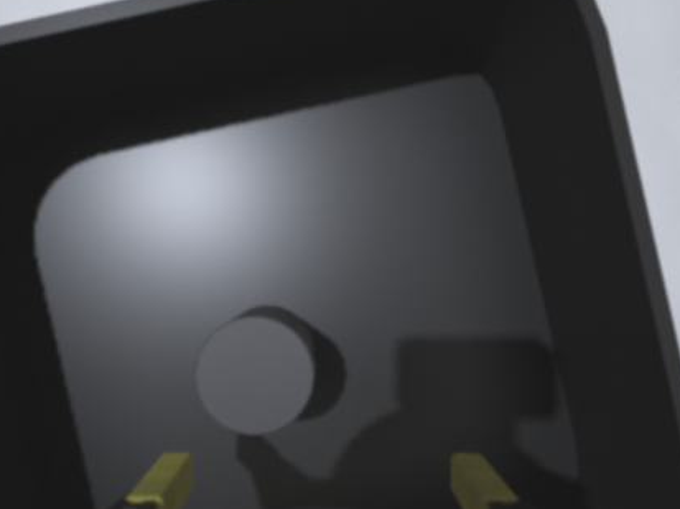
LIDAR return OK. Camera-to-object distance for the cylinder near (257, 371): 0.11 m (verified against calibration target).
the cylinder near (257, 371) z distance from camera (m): 0.11
